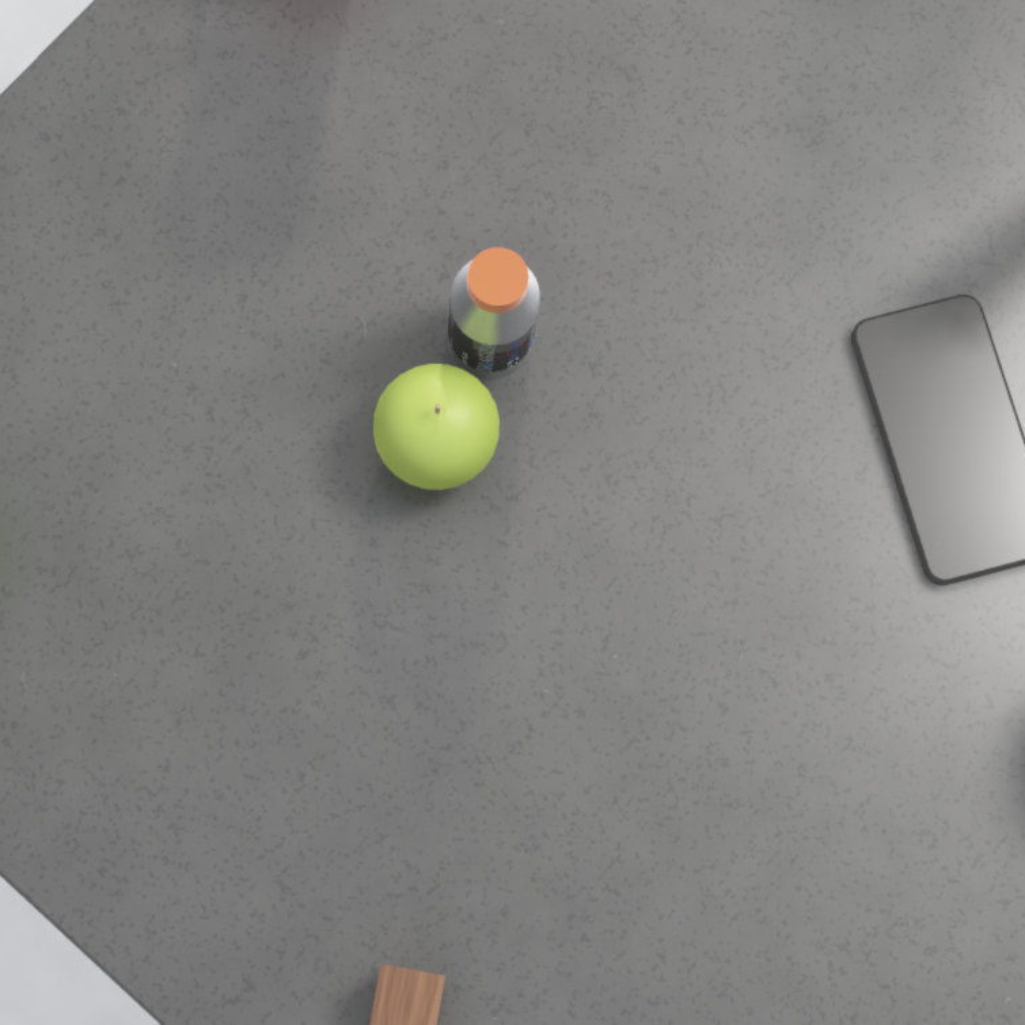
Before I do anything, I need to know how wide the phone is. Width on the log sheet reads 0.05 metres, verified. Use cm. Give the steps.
True size = 5.0 cm (from the question)
Answer: 5.0 cm
